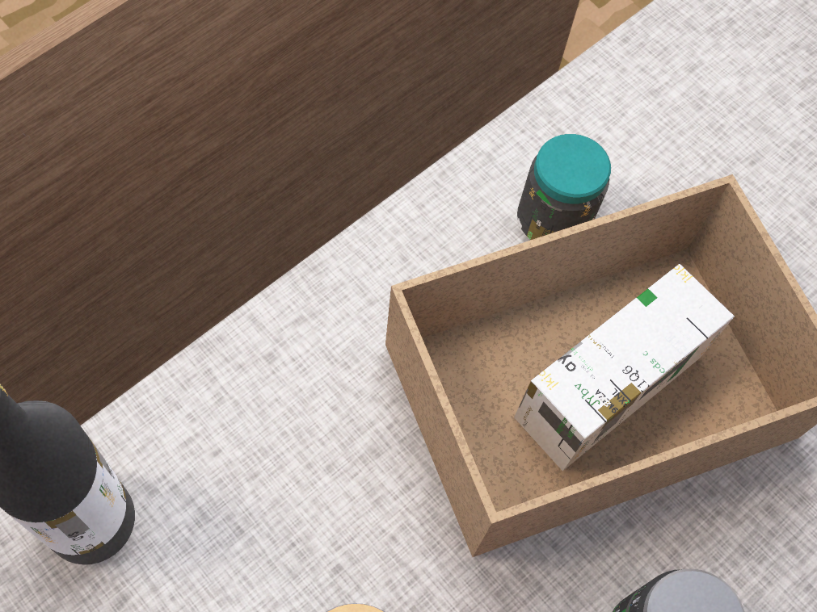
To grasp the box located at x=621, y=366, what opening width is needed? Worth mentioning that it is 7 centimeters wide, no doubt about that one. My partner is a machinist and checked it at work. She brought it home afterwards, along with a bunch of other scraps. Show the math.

True size = 7.0 cm (as stated)
Answer: 7.0 cm
